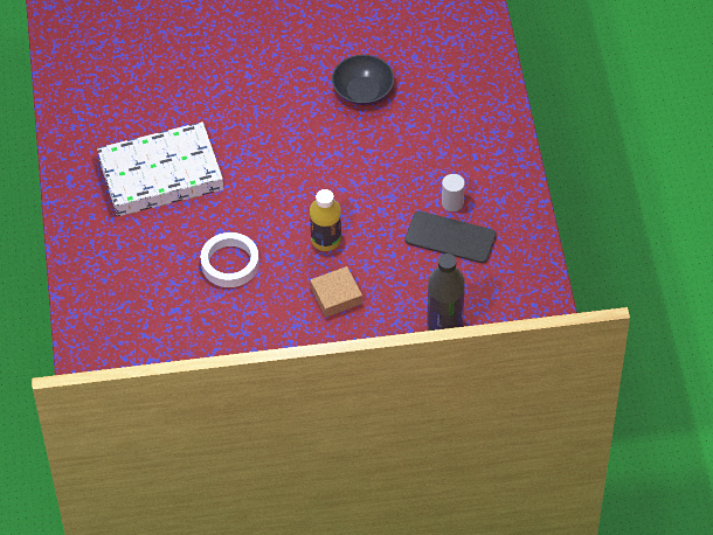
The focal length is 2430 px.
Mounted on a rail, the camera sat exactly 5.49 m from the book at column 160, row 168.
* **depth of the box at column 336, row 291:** 5.3 m
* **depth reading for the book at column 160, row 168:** 5.49 m
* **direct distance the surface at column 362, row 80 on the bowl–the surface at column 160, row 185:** 0.57 m
